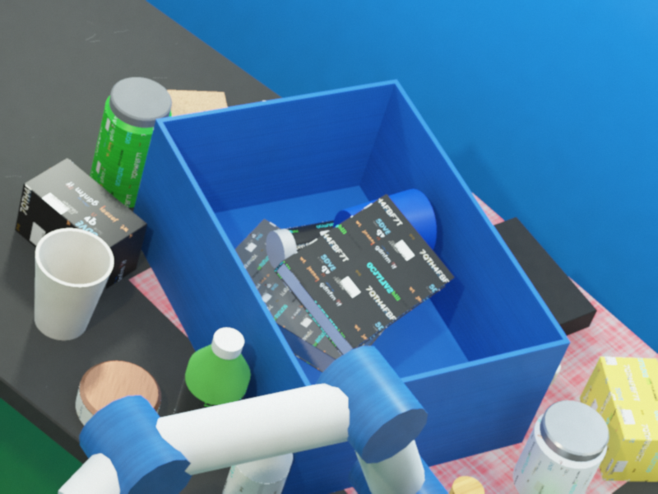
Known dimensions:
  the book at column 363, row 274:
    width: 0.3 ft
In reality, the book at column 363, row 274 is 0.3 ft wide.
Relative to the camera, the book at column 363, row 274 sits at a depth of 5.7 ft.
